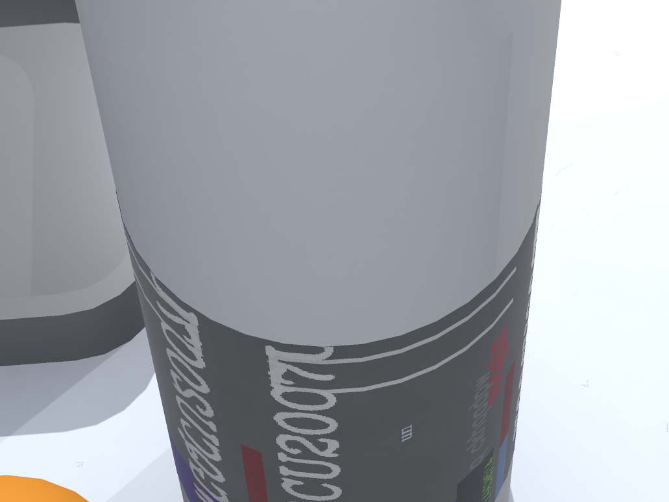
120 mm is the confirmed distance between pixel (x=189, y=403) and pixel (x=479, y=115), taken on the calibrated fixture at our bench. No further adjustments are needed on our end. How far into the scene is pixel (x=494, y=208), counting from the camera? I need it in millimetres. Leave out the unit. 351
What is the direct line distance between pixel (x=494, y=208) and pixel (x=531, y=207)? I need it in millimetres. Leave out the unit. 24
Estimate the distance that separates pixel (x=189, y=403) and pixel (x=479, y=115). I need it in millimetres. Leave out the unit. 120
